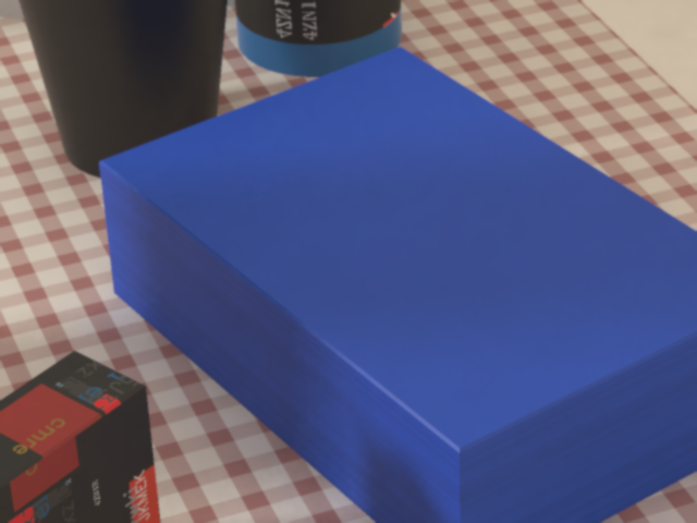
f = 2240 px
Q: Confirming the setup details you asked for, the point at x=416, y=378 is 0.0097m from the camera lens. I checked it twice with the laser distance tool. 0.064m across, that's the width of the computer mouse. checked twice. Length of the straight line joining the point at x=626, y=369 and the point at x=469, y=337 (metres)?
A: I get 0.048m.
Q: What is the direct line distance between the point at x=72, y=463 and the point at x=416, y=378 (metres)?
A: Just about 0.104m.
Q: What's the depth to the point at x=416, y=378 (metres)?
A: 0.0097m can't be right. It looks like about 0.653m.
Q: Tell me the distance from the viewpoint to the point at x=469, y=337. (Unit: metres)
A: Around 0.669m.
